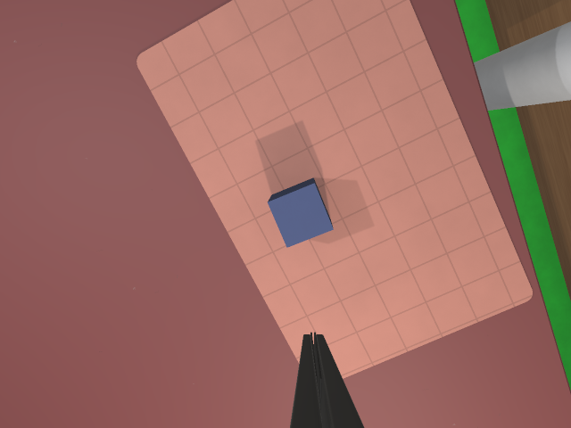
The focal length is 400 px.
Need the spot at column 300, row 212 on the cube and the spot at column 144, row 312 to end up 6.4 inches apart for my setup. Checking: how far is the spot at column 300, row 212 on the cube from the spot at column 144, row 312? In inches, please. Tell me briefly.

roughly 7.6 inches

